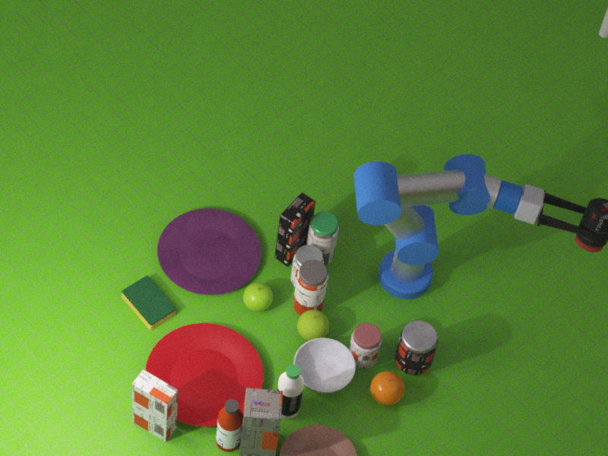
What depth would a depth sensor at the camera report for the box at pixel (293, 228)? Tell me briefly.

Roughly 12.3 ft from the viewpoint.

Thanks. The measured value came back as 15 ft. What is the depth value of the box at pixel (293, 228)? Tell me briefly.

Depth: 15 ft.

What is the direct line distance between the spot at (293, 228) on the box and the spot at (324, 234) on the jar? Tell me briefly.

Straight line: 0.3 ft.

